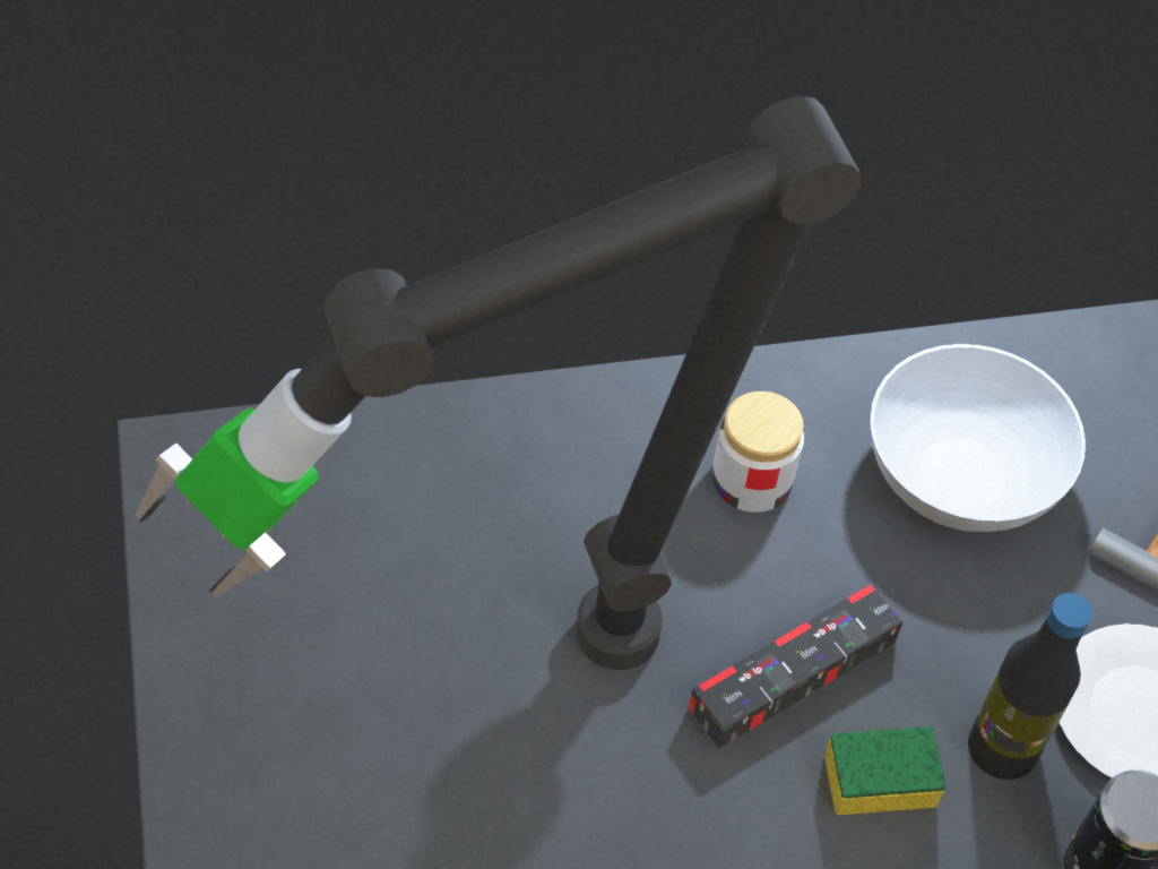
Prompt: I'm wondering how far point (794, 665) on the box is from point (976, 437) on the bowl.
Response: about 1.1ft

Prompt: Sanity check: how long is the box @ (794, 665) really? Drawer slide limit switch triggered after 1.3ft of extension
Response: about 0.6ft

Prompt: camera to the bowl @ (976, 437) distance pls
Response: about 6.1ft

